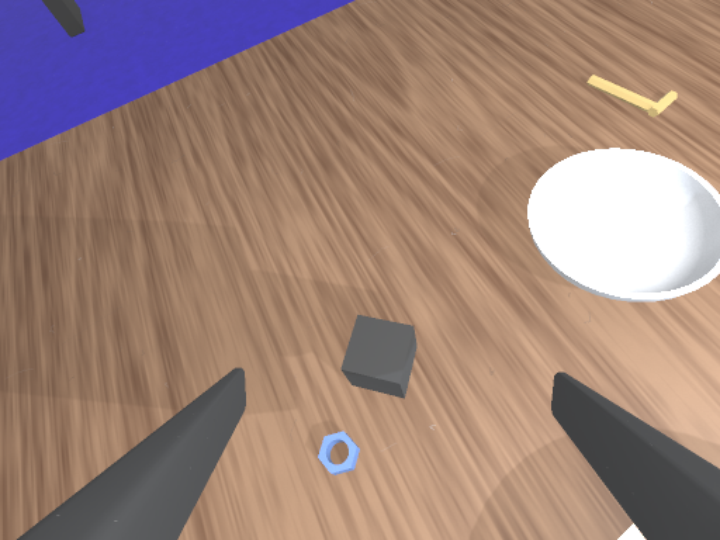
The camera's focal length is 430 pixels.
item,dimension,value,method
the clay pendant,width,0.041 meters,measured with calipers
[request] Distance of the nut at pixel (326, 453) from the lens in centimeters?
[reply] 19.7 centimeters
